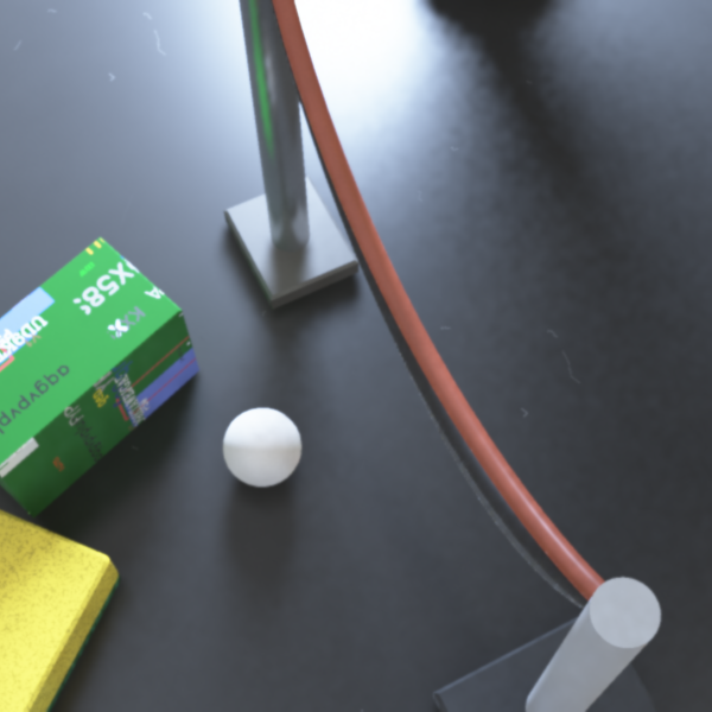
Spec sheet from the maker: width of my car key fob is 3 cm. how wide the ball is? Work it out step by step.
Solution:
Depth ≈ 67.3 cm
Edge pixels: (227, 430), (295, 464)
Apparent size = √((295 − 227)² + (464 − 430)²) = 76 px
Focal length ≈ 1240 px
Physical size = depth × apparent size ÷ focal length = 67.3 × 76 ÷ 1240 = 4.1 cm
